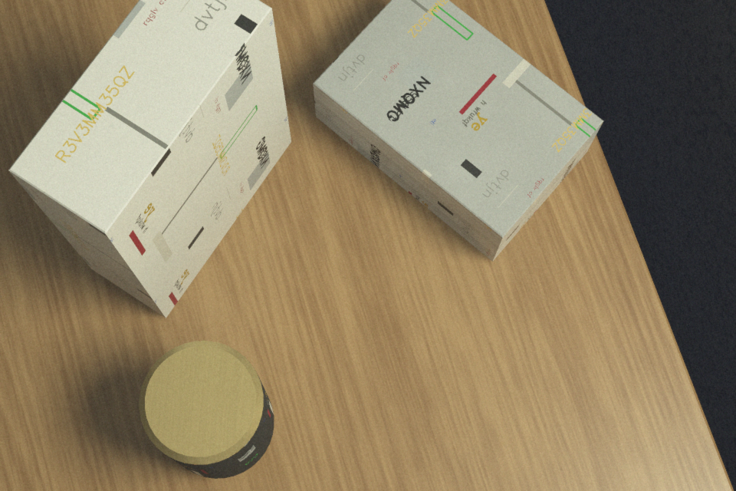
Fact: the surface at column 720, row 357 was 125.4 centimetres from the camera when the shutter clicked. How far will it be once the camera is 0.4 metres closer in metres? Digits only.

0.854

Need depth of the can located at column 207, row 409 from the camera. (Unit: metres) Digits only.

0.745

